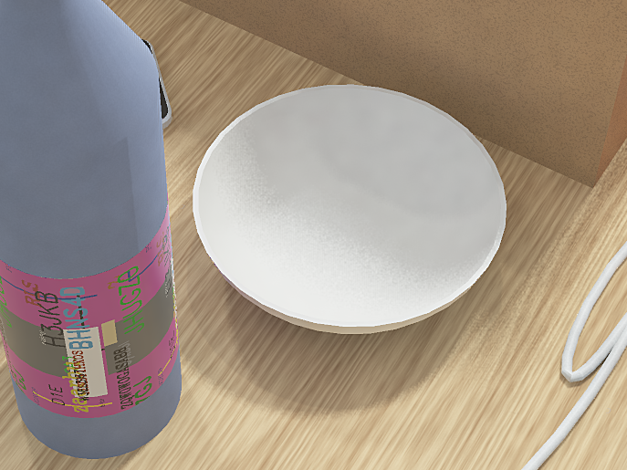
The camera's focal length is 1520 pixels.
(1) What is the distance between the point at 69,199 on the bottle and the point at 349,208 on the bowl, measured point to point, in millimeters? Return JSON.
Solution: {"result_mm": 291}
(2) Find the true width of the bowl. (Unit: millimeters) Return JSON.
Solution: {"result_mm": 171}
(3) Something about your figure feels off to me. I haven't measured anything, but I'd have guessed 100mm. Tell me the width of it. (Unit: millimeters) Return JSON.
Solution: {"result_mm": 171}
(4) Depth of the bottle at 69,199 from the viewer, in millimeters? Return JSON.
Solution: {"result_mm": 626}
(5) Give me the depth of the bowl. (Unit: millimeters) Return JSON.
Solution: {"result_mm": 885}
